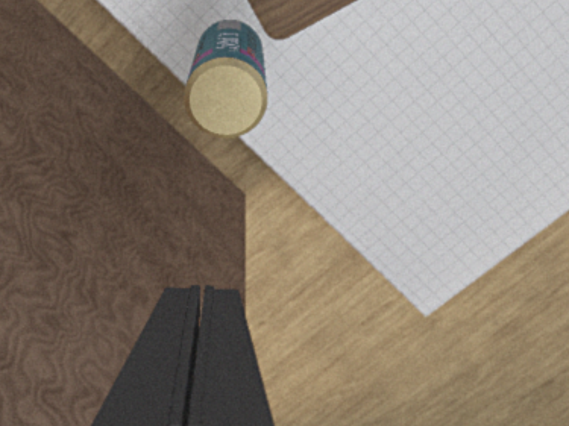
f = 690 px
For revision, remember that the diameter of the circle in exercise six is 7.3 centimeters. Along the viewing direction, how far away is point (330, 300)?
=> It's roughly 144.5 centimeters from the lens.
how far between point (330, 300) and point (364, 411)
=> Estimated: 30.3 centimeters.
